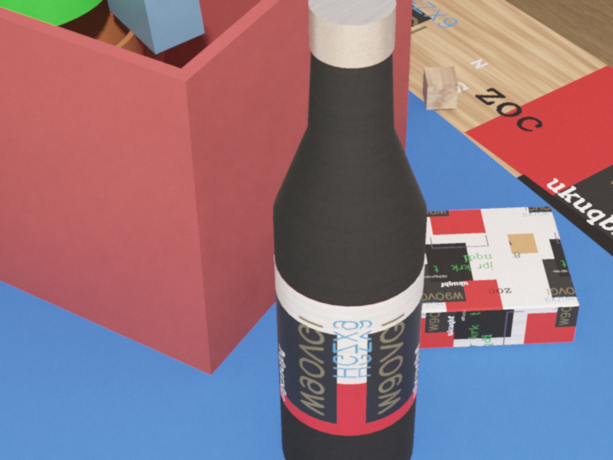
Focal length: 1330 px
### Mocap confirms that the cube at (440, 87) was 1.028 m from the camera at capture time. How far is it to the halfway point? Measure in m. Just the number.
0.514

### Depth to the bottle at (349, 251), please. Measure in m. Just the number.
0.64

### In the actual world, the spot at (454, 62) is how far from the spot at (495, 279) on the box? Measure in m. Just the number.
0.301

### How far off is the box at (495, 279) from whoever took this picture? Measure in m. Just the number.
0.844

